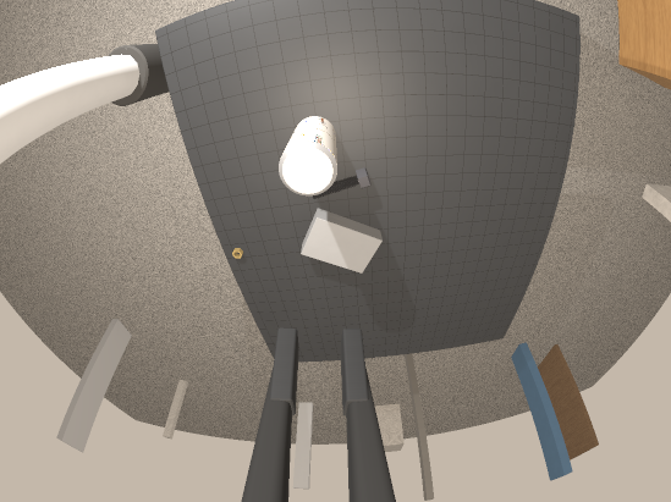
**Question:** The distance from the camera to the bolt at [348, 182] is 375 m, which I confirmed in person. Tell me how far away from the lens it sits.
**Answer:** About 375 mm, going by the photo. Is 375 m a typo?

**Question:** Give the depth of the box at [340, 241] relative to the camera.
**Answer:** 419 mm

